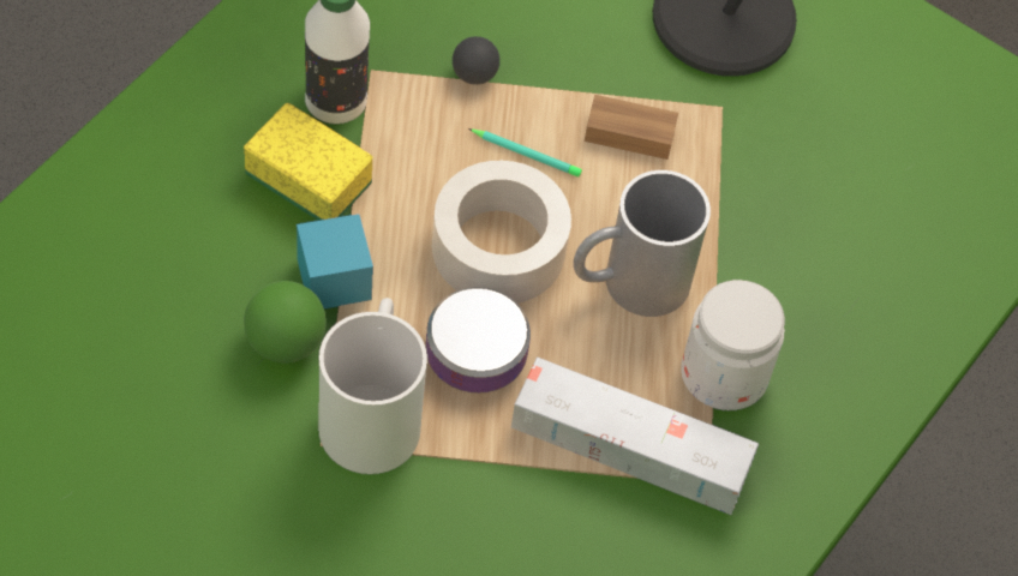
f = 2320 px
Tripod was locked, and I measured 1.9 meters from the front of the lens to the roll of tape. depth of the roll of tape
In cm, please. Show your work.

Distance from the camera ≈ 190.0 cm (given)
No estimate is needed, so the answer is 190.0 cm.
